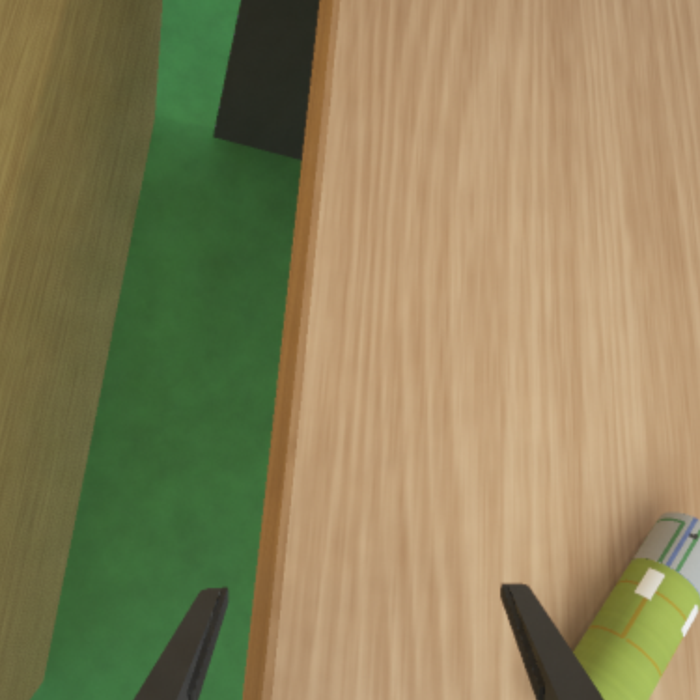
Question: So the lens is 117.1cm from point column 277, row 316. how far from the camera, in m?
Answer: 1.171

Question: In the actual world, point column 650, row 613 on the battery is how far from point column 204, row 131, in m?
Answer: 1.222

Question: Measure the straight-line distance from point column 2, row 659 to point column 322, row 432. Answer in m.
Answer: 0.498

